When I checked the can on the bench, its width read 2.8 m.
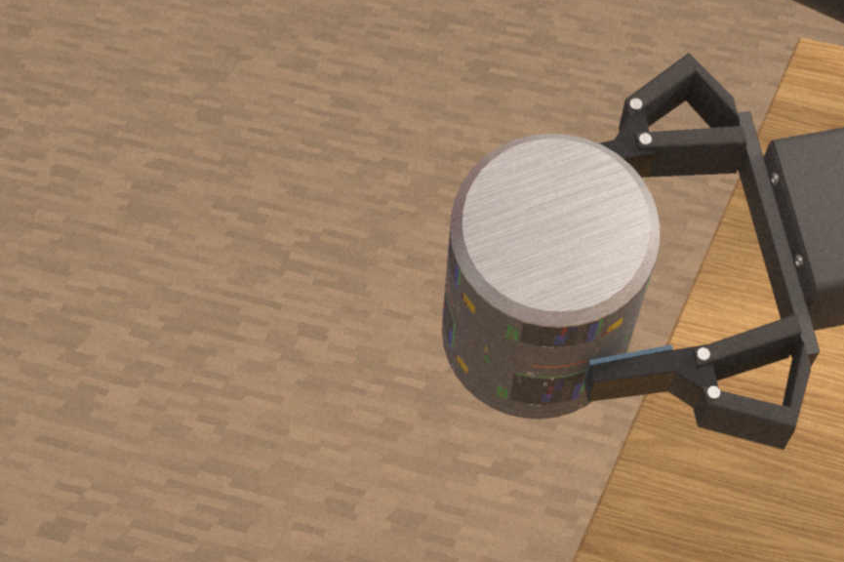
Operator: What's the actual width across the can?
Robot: It looks closer to 2.8 in, so I'd double-check that 2.8 m.
